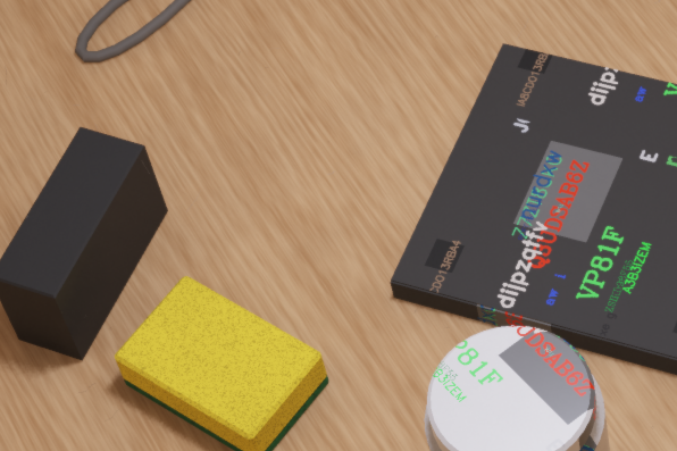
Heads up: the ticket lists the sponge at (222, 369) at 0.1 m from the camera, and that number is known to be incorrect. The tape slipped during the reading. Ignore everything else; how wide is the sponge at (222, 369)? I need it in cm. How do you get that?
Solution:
Distance from the camera ≈ 134.8 cm
Edges: (188, 422), (254, 315)
Span in the image = sqrt((254 - 188)^2 + (422 - 315)^2) = 126 px
Focal length ≈ 2560 px
Physical span = distance from the camera * span in the image / focal length = 134.8 * 126 / 2560 = 6.6 cm
